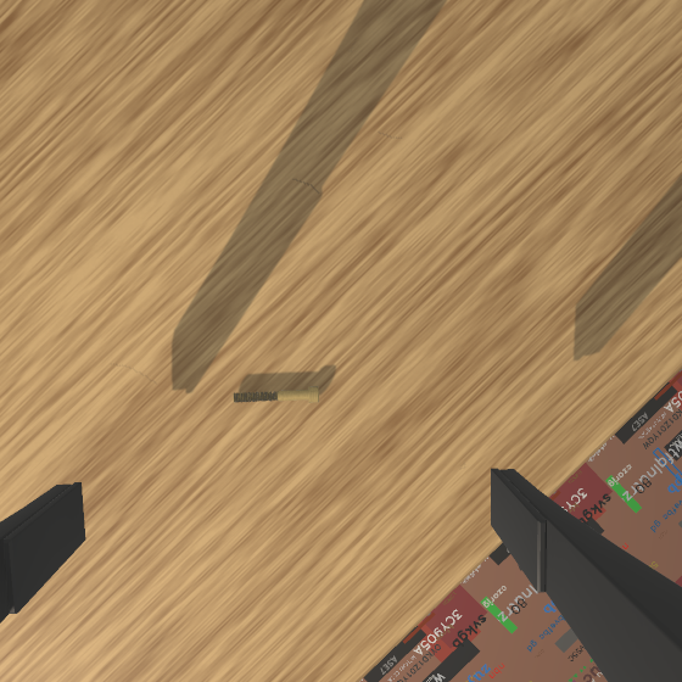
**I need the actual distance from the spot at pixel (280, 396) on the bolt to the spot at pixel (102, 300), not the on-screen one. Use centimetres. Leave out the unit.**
5.6

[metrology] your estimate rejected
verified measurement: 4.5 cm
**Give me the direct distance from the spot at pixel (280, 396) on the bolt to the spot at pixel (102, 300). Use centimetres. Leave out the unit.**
4.5

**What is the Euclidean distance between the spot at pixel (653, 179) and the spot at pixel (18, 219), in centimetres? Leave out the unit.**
14.4

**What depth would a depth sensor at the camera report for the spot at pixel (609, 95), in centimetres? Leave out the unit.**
13.2

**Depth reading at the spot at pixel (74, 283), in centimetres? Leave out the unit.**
12.7

